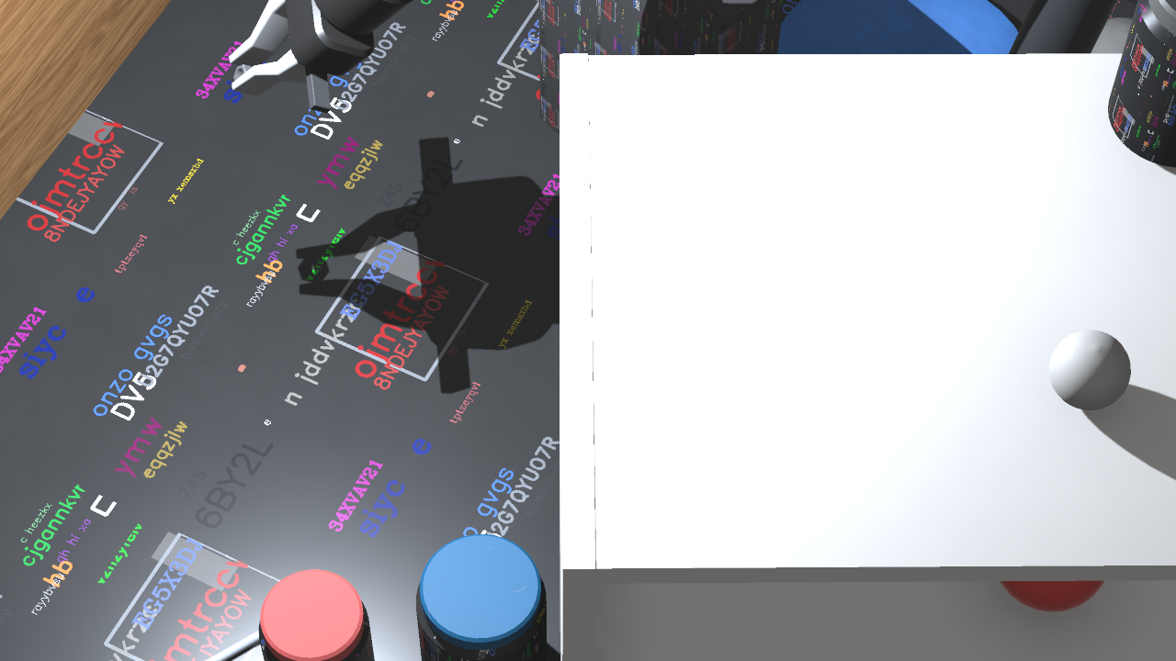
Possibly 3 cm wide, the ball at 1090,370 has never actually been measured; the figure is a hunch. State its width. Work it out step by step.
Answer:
Distance ~ 124.8 cm
Edges: (1061, 341), (1117, 397)
Size in pixels = sqrt((1117 - 1061)**2 + (397 - 341)**2) = 79 px
Focal length ~ 2550 px
Physical size = distance * size in pixels / focal length = 124.8 * 79 / 2550 = 3.9 cm
